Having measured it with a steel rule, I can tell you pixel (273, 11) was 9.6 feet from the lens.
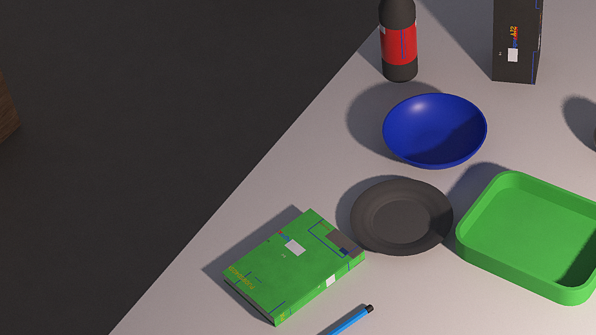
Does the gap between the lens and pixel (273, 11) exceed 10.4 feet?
No.
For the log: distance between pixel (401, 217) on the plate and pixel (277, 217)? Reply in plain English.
0.5 feet
